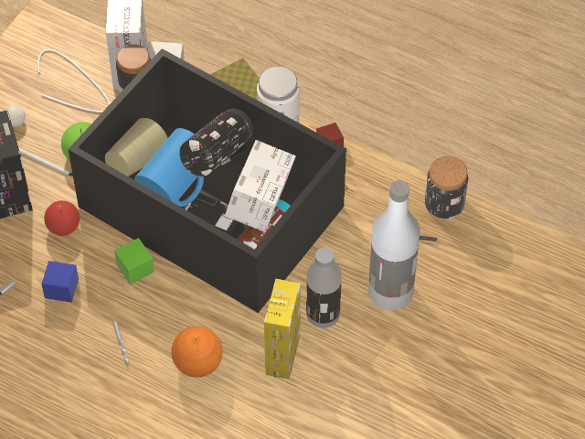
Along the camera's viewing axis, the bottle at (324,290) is 9.2 feet out.
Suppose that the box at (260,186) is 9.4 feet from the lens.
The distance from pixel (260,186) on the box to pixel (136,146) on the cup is 0.8 feet.
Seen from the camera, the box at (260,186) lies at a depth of 9.4 feet.
